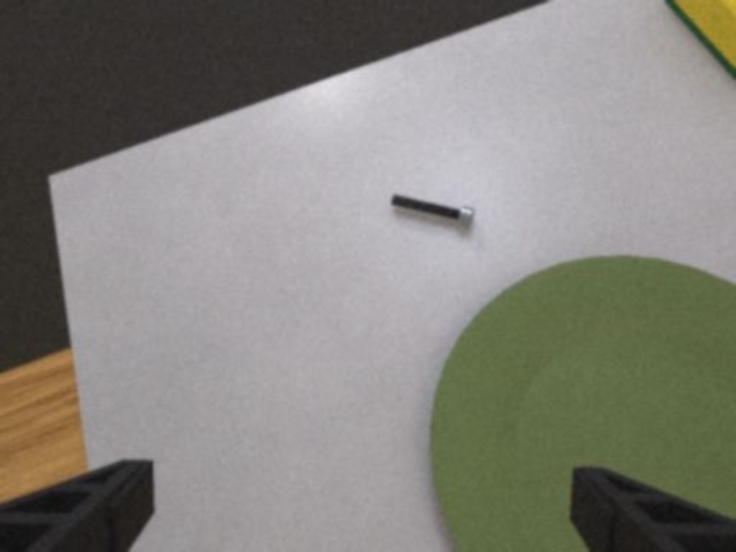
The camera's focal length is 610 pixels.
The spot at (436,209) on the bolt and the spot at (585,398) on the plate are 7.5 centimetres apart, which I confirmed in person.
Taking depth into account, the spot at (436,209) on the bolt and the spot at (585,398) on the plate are 7.5 centimetres apart.
